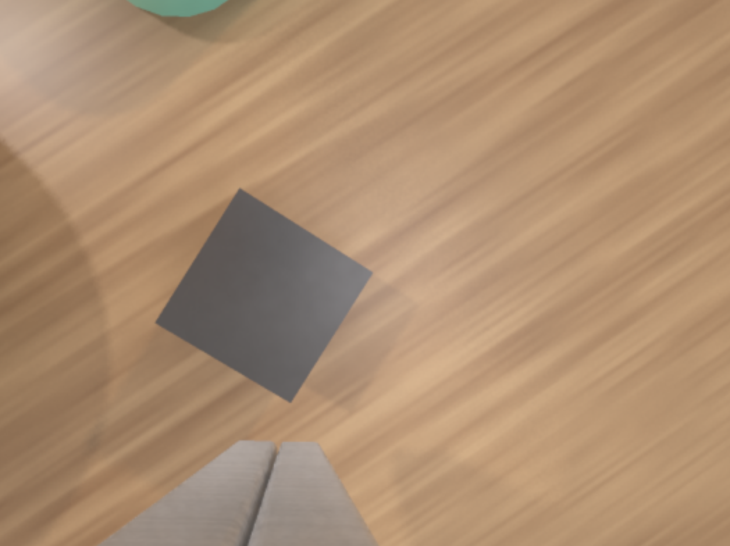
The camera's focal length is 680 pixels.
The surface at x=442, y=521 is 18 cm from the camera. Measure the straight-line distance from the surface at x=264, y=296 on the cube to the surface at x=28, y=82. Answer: The vector from the surface at x=264, y=296 on the cube to the surface at x=28, y=82 has a length of 8.1 cm.
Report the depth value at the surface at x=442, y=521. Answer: The surface at x=442, y=521 has a depth from the camera of 18 cm.
